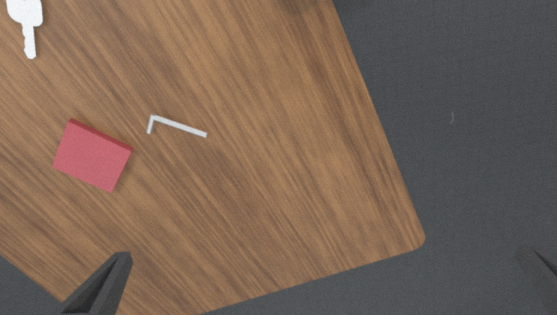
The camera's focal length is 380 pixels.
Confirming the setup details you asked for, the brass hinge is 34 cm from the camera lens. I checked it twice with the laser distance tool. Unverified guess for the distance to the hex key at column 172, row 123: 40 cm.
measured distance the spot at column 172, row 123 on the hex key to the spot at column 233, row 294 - 23.1 cm
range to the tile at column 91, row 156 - 33.4 cm
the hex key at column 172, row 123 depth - 31.6 cm
